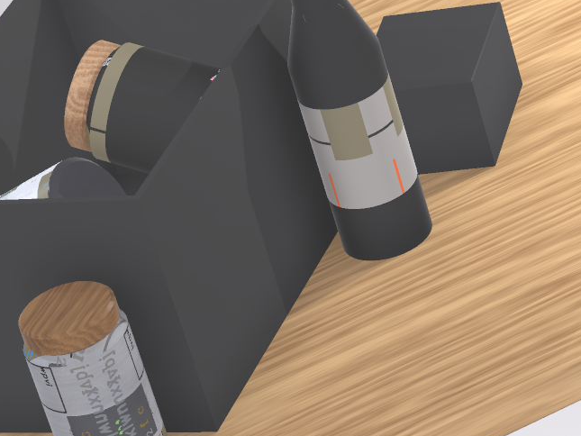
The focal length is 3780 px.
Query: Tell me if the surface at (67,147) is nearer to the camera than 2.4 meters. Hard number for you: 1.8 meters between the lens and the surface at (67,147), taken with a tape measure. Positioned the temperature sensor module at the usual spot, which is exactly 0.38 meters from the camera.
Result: yes
